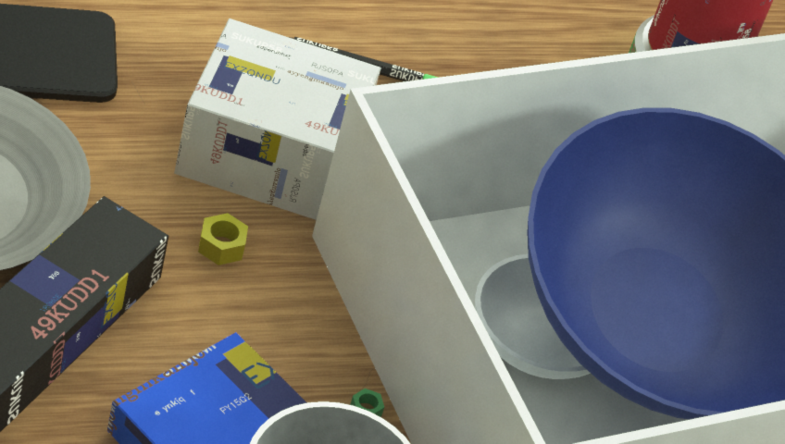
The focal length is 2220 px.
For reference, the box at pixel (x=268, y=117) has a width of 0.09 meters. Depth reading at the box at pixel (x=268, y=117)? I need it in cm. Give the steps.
Actual span ~ 9.0 cm (your figure)
Edge pixels: (193, 93), (336, 139)
Apparent span = sqrt((336 - 193)**2 + (139 - 93)**2) = 150 px
Distance = focal length * actual span / apparent span = 2220 * 9.0 / 150 = 133.2 cm
